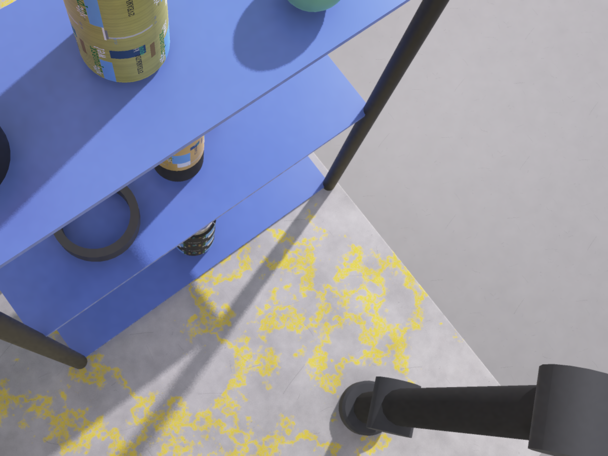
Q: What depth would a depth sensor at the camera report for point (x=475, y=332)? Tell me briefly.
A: 182.1 cm from the camera.
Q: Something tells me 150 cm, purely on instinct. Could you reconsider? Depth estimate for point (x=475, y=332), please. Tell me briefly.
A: About 182.1 cm.
